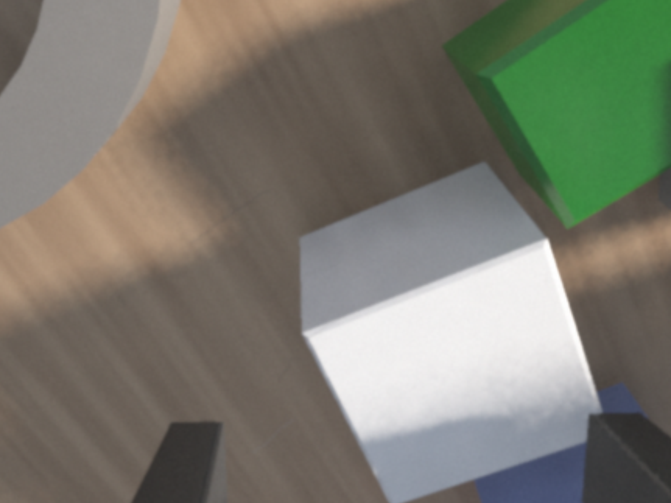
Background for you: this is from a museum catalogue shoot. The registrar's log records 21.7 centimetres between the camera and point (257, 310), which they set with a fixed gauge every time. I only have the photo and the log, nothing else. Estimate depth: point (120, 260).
20.8 centimetres.
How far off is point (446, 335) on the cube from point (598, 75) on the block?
6.3 centimetres.
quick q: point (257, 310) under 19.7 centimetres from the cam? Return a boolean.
False
